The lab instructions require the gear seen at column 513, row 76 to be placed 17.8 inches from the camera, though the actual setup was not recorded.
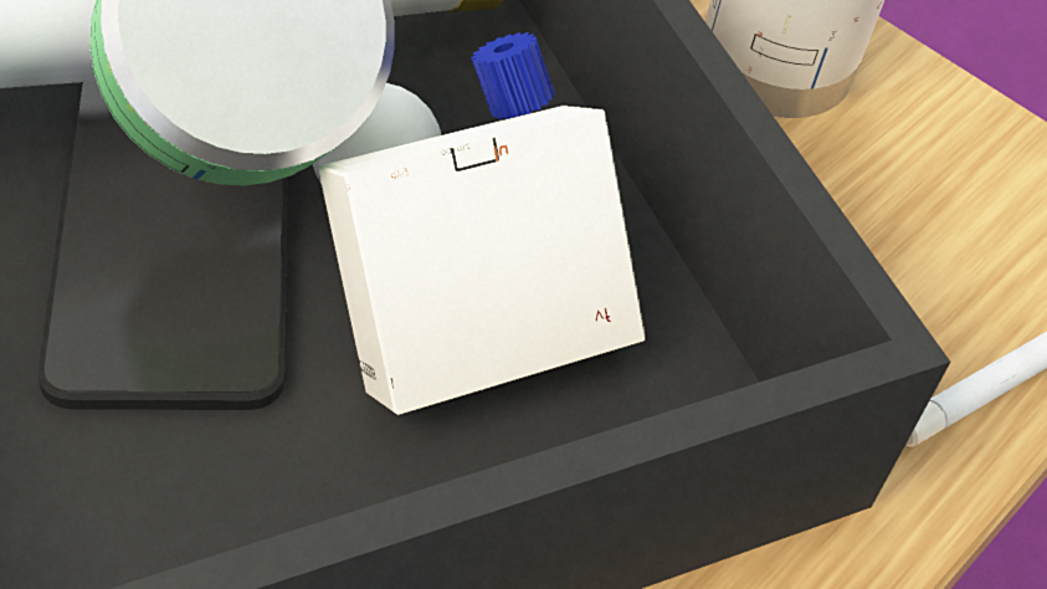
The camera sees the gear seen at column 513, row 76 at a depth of 19.5 inches.
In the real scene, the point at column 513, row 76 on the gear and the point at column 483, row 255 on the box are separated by 2.4 inches, point to point.
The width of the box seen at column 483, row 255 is 3.3 inches.
